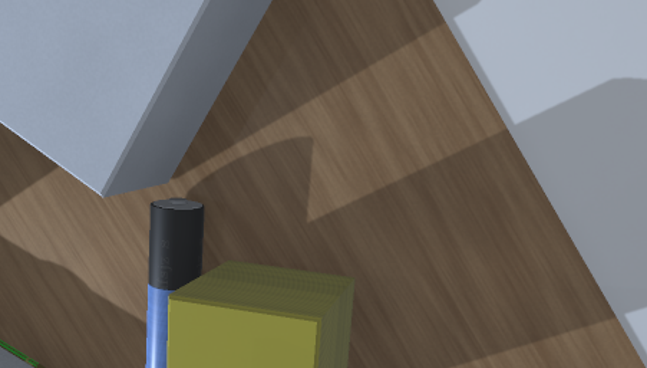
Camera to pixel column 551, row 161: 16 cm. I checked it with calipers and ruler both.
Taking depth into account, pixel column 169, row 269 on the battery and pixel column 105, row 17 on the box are 7 cm apart.
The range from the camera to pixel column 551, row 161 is 16 cm.
